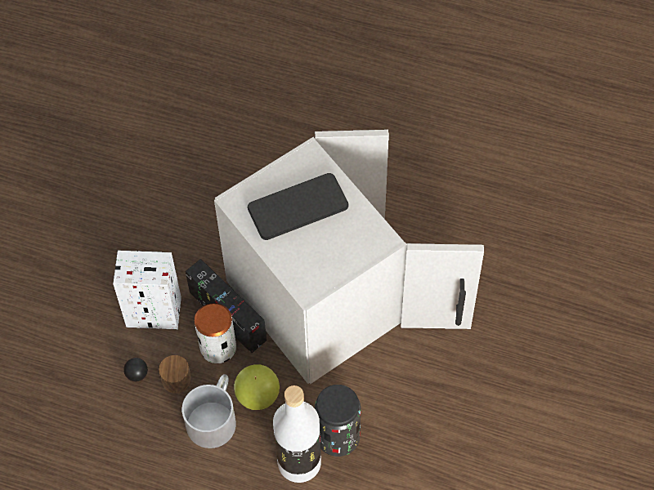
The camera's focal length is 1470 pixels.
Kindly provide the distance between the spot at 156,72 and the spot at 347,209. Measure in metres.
0.69 meters

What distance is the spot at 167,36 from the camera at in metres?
3.01 meters

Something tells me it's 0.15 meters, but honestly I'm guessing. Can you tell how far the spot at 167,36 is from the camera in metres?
3.01 meters

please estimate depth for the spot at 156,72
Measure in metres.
2.97 meters

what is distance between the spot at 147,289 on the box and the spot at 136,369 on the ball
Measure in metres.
0.16 meters

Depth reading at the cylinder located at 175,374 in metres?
2.59 meters

